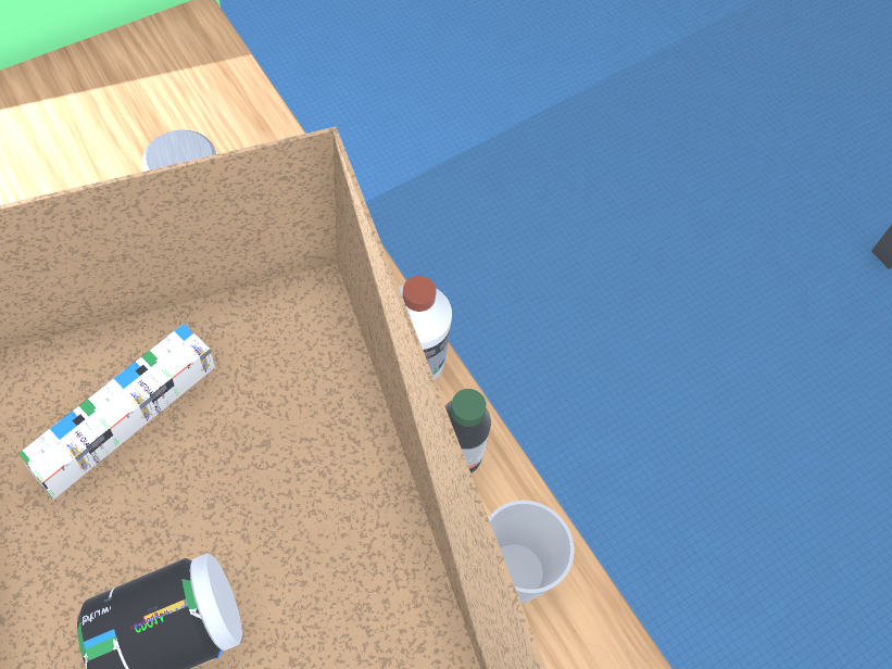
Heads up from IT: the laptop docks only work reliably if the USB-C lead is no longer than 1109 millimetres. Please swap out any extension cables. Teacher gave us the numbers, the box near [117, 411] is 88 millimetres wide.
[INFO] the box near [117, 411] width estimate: 88 millimetres
